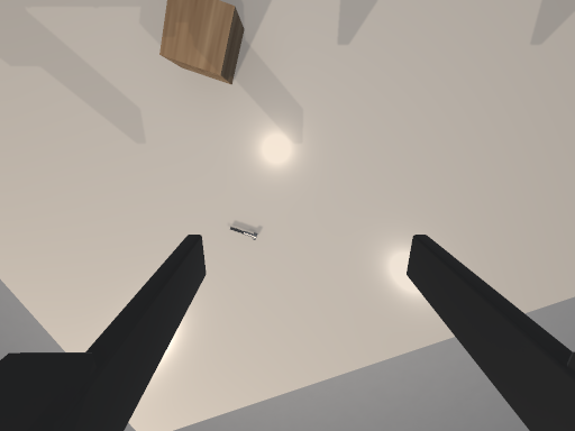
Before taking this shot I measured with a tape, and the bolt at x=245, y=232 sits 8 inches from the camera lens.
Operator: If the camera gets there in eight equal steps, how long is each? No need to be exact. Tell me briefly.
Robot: It works out to 1 inch.
